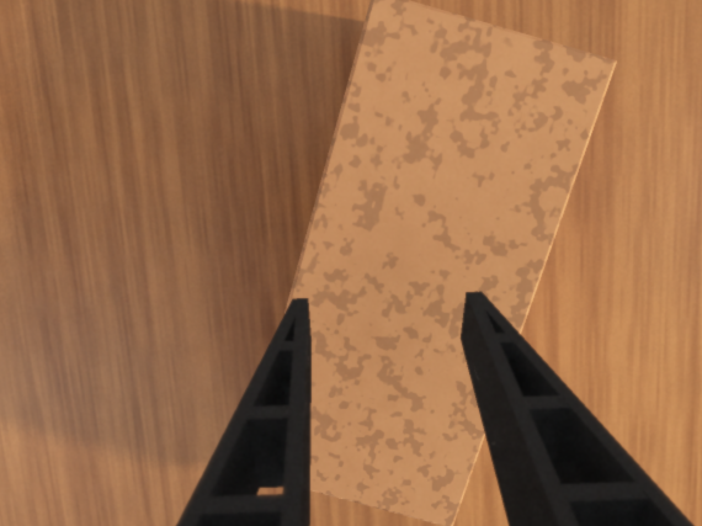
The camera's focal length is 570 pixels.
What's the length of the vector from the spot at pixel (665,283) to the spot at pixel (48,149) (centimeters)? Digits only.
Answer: 18.5
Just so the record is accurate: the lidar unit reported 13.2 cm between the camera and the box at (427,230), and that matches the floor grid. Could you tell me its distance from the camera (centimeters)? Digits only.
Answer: 13.2
